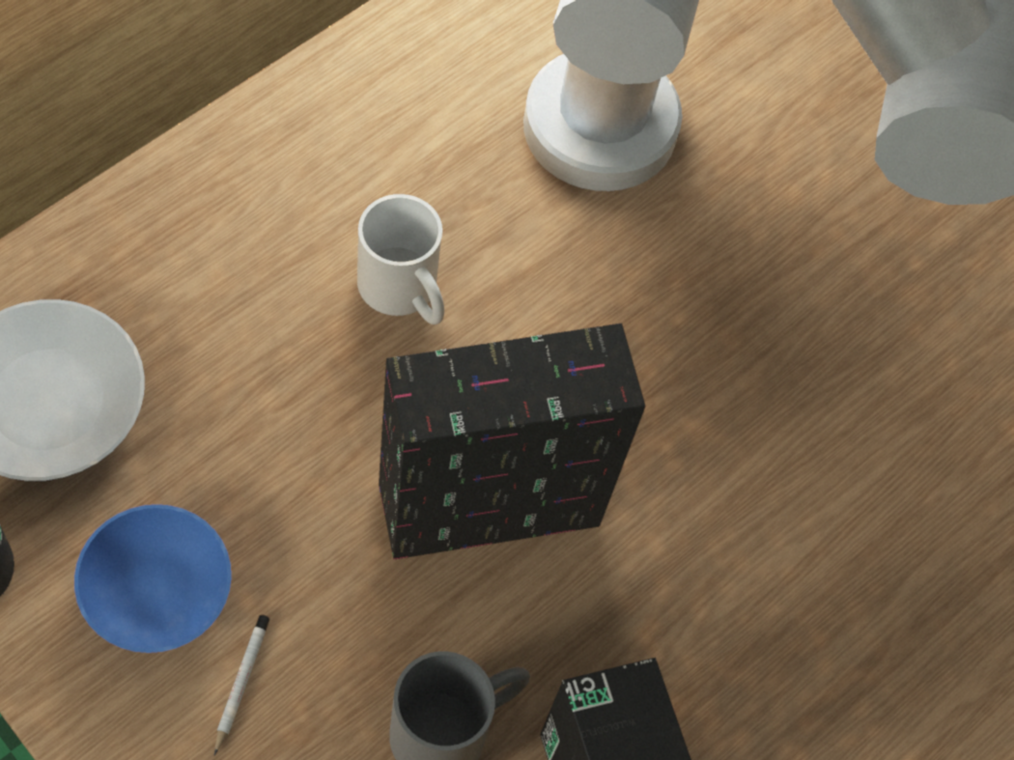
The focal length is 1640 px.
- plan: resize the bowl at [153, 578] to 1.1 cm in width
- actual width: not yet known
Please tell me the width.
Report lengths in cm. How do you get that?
Depth ≈ 125.8 cm
Endpoints: (97, 633), (207, 523)
Size in pixels = √((207 - 97)² + (633 - 523)²) = 156 px
Physical size = depth · size in pixels / focal length = 125.8 · 156 / 1640 = 12.0 cm
